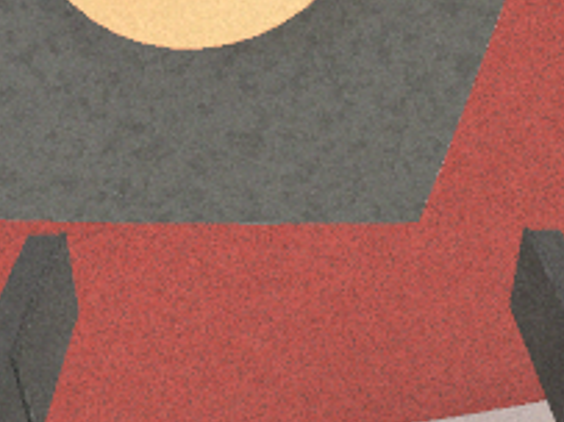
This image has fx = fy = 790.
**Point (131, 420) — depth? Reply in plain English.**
About 1804 mm.

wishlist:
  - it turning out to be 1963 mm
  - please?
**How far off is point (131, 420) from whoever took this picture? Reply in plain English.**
Its depth is about 1804 mm.

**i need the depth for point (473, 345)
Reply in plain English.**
Looks like 2000 mm.

